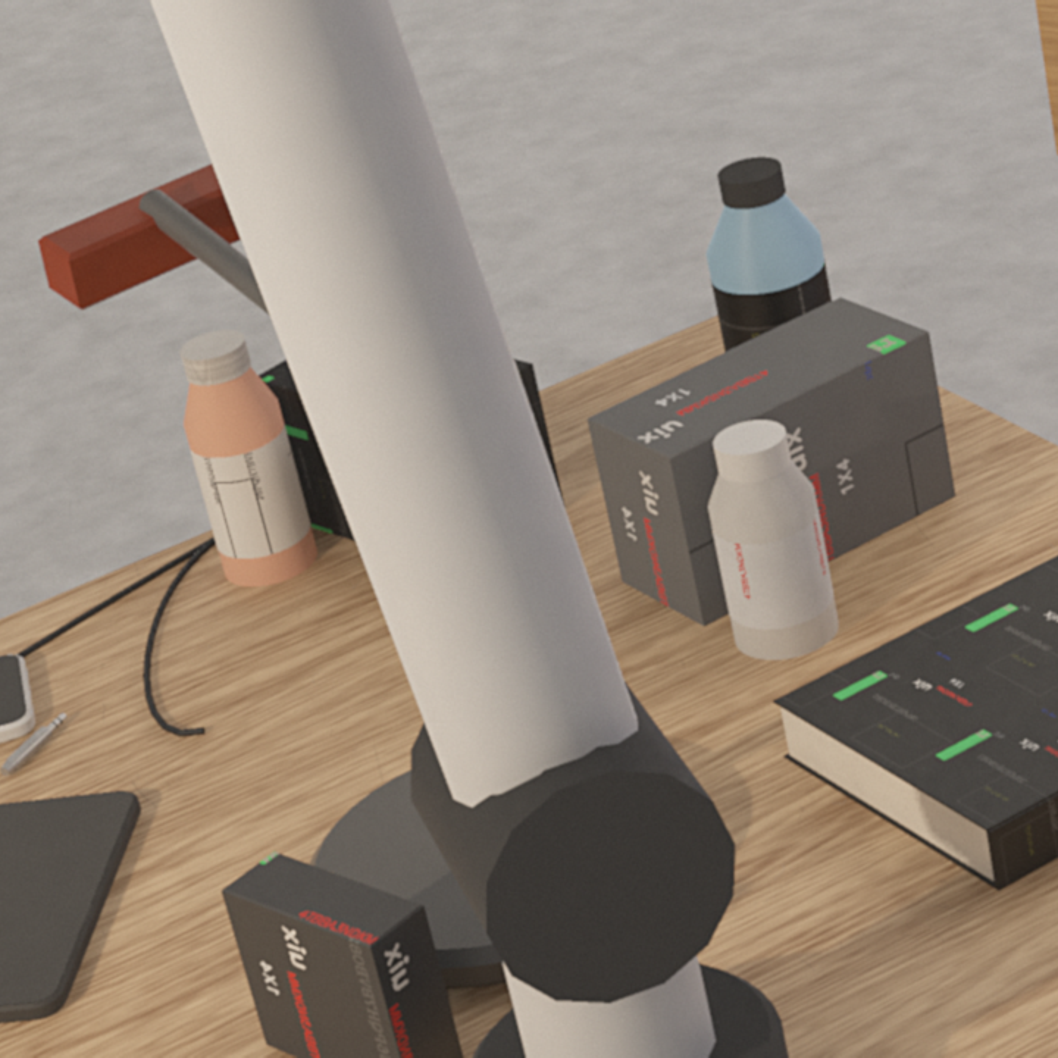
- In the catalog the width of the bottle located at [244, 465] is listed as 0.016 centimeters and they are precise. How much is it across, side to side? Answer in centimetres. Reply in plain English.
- About 4.3 centimeters, going by the photo. Is 0.016 centimeters a typo?
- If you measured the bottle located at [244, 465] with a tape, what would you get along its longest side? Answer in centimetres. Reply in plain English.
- Roughly 12.1 centimeters at its longest.
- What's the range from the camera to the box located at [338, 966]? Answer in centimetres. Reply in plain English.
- About 118 centimeters.
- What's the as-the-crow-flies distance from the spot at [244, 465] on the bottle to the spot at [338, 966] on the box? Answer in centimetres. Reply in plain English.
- Estimated: 40.6 centimeters.
